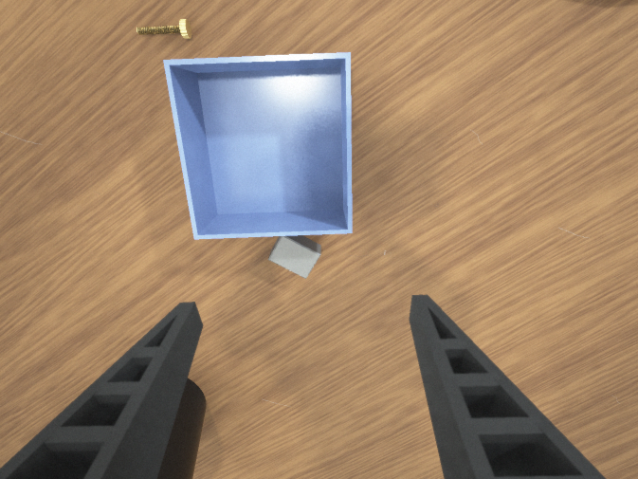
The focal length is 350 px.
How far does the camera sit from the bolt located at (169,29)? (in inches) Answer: 7.7 in
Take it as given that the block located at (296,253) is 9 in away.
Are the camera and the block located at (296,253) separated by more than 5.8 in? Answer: Yes
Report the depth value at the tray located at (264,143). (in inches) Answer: 8.6 in
